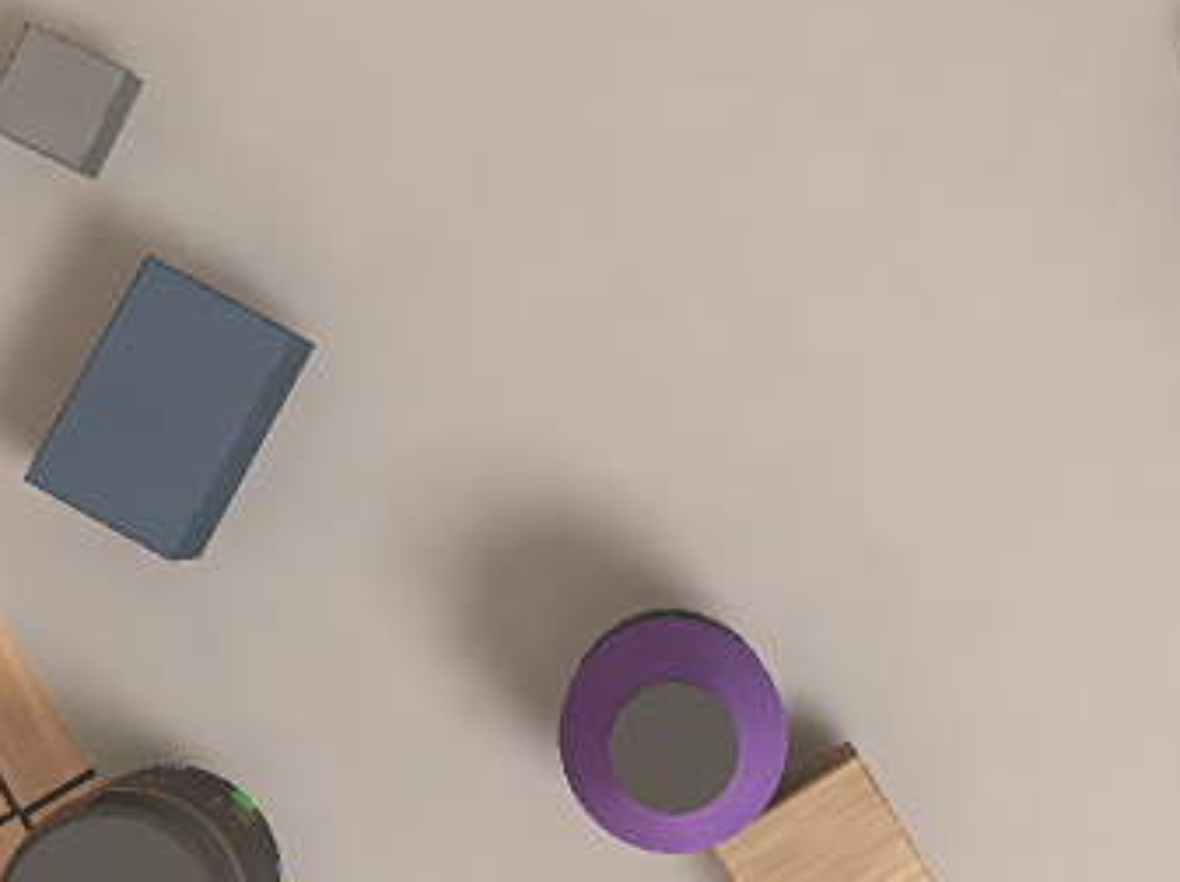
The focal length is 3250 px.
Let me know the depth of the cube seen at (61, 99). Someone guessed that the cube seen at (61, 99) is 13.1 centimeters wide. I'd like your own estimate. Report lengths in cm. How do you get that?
True size ≈ 3.6 cm
Edge pixels: (3, 71), (119, 128)
Size in the image = √((119 − 3)² + (128 − 71)²) = 129 px
Distance from the camera = focal length × true size / size in the image = 3250 × 3.6 / 129 = 90.7 cm
